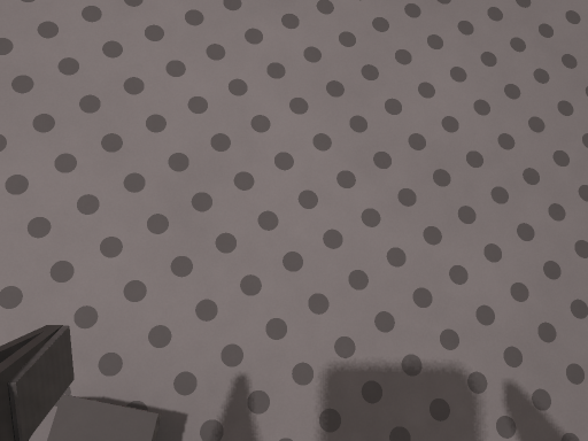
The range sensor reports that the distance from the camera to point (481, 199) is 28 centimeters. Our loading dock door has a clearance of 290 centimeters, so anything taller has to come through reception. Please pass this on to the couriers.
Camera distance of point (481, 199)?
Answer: 28 centimeters.
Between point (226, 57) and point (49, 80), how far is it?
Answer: 8 centimeters.
